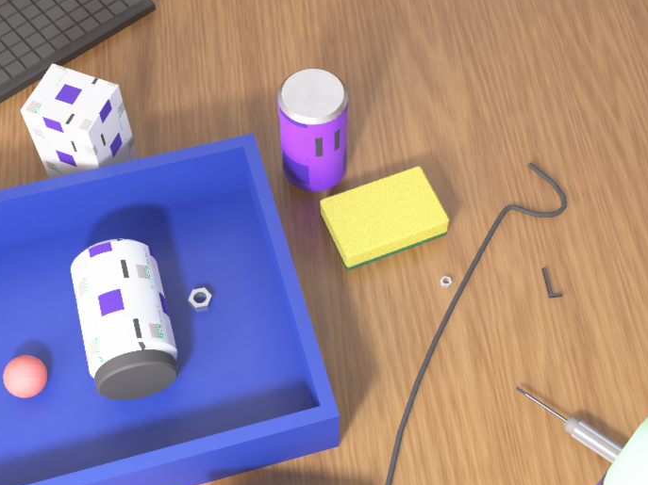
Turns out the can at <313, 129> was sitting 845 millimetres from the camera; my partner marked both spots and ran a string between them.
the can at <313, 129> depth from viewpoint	845 millimetres
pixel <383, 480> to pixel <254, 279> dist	203 millimetres
